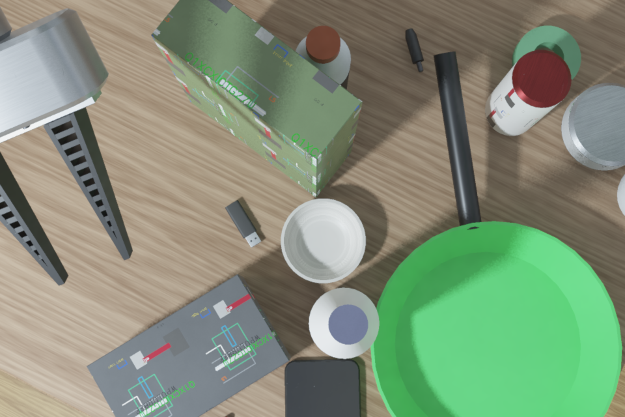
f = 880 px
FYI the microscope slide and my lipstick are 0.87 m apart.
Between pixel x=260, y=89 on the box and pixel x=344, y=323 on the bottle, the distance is 0.19 m.
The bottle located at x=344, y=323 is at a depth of 0.66 m.
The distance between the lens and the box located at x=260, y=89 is 0.69 m.
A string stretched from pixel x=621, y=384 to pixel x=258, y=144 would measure 1.01 m.
